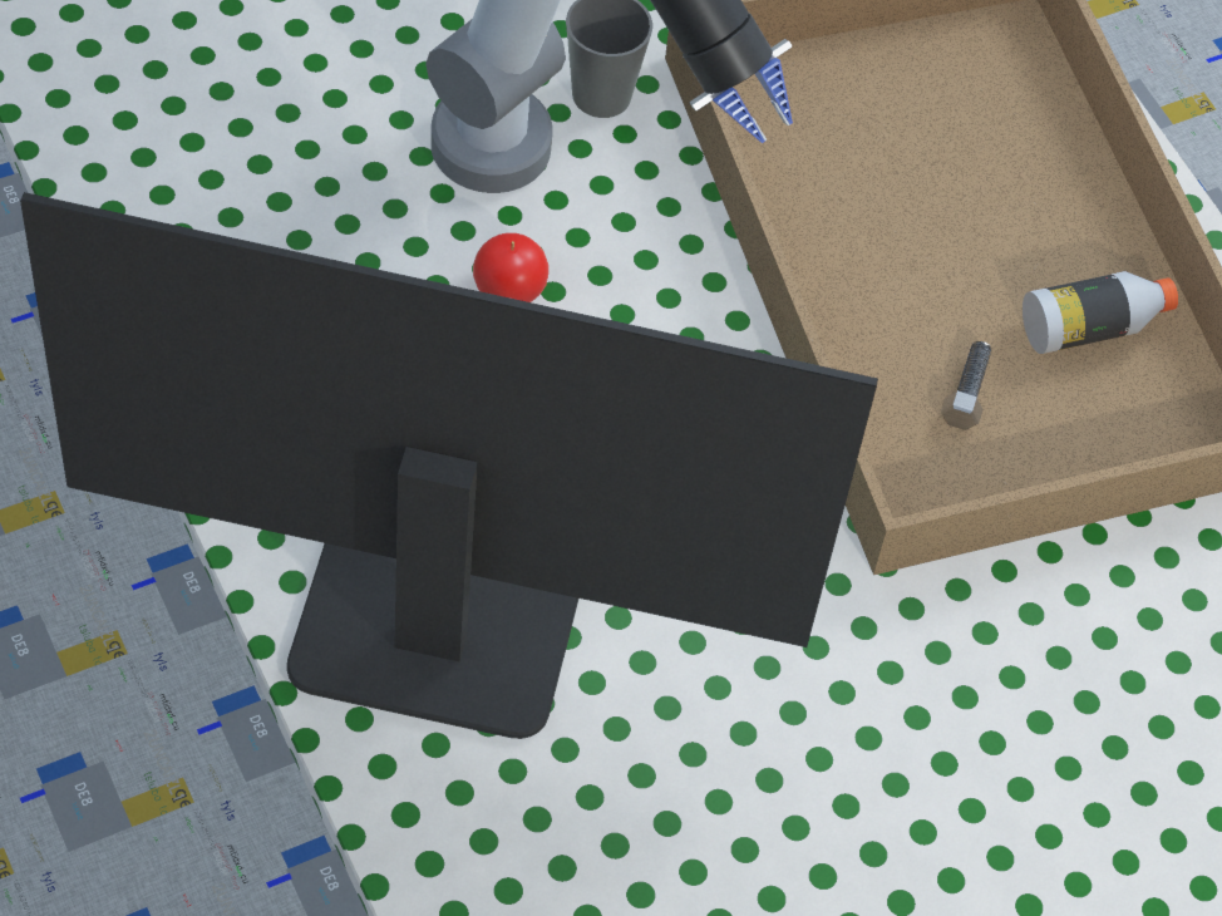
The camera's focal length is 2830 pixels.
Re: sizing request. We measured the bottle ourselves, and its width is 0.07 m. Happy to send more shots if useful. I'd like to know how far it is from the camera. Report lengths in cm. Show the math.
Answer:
Physical size = 7.0 cm (given)
Opposite edges: (1094, 277), (1107, 339)
Size in the image = sqrt((1107 - 1094)**2 + (339 - 277)**2) = 63 px
Distance = focal length * physical size / size in the image = 2830 * 7.0 / 63 = 314.4 cm
